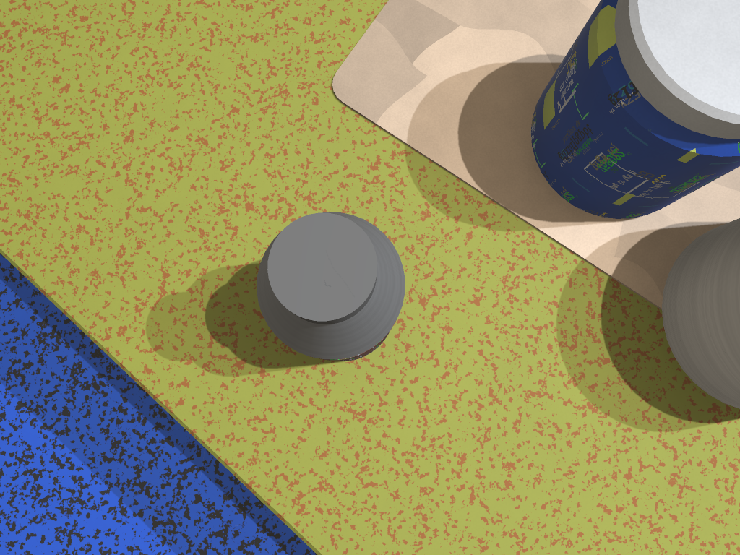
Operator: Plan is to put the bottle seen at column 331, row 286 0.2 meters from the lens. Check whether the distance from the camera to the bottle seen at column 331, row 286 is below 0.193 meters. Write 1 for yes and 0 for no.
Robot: 1
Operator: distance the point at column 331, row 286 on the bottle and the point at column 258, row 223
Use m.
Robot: roughly 0.138 meters
